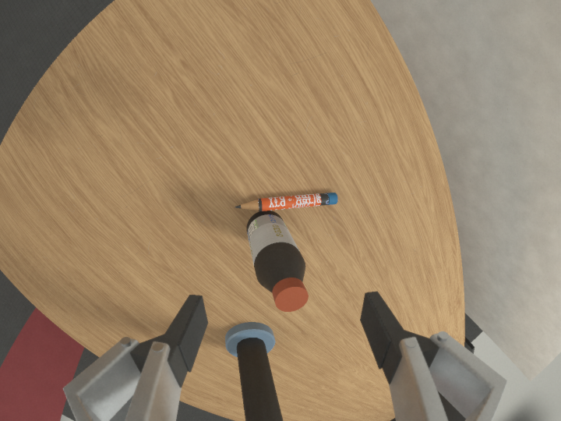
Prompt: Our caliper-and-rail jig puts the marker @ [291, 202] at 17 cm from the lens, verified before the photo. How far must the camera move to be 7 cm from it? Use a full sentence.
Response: Going by the figure you gave, it's 10 cm.

